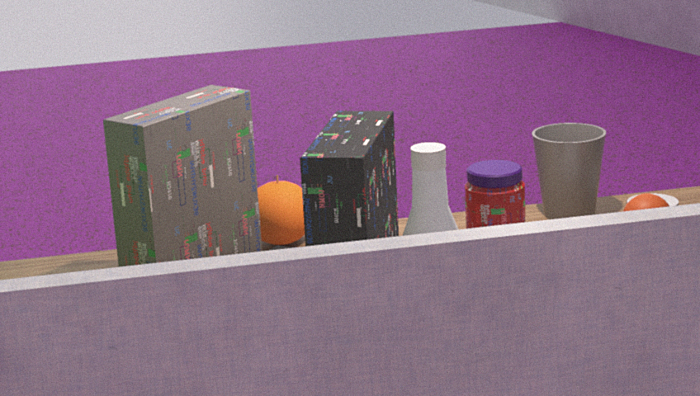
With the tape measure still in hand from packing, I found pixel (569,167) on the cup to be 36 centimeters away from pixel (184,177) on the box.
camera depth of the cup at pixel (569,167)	132 centimeters
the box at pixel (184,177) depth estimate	117 centimeters
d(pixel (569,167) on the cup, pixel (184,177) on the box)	36 centimeters
